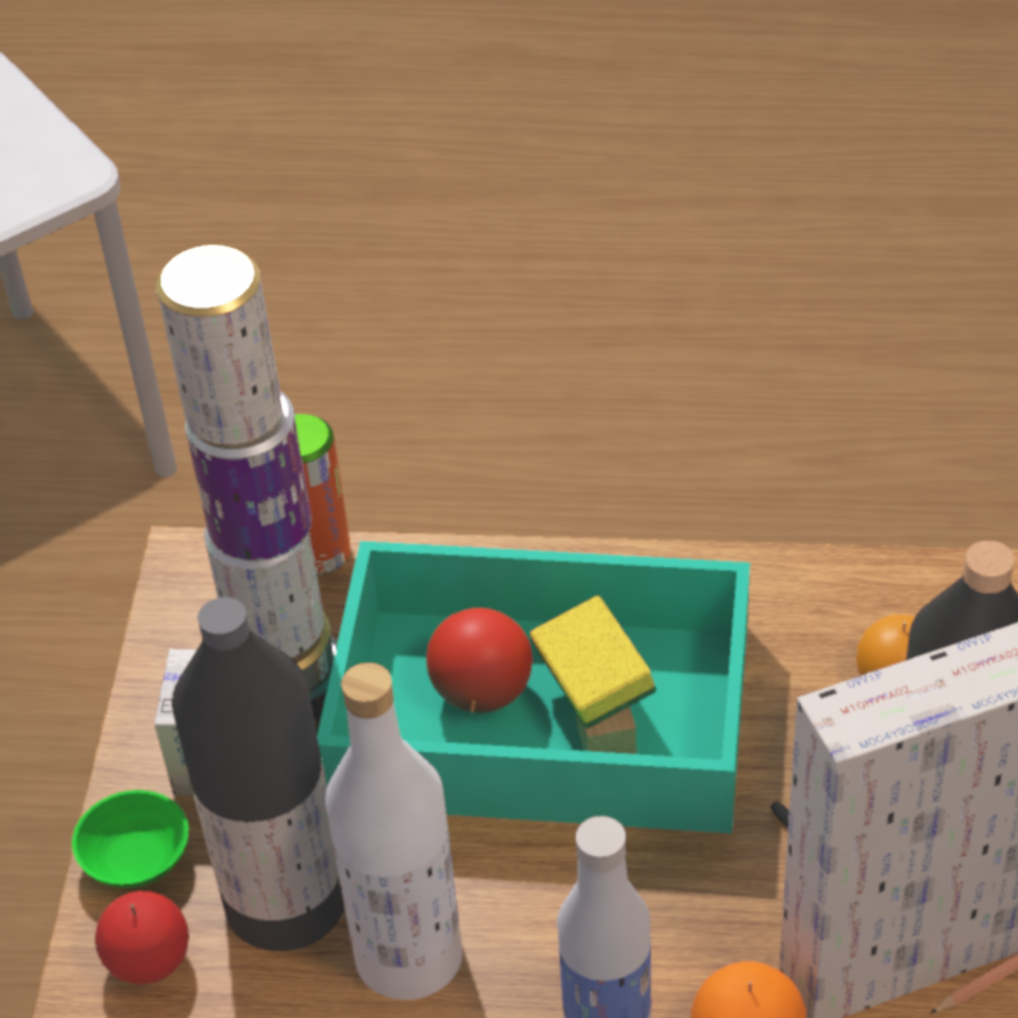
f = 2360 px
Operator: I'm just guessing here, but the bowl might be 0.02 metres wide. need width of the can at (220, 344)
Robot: 0.06 metres
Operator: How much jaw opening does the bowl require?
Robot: 0.08 metres
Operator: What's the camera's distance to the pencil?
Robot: 1.63 metres
